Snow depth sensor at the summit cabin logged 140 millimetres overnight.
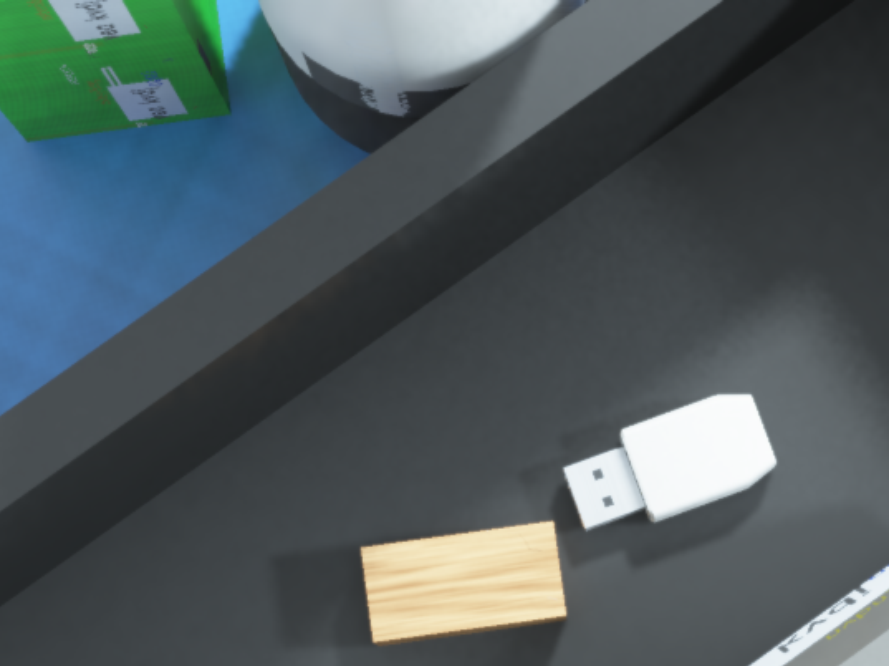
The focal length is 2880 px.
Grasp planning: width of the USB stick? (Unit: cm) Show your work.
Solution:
Depth ≈ 52.3 cm
Edge pixels: (652, 420), (685, 510)
Size in the image = sqrt((685 - 652)^2 + (510 - 420)^2) = 96 px
Real size = depth * size in the image / focal length = 52.3 * 96 / 2880 = 1.7 cm
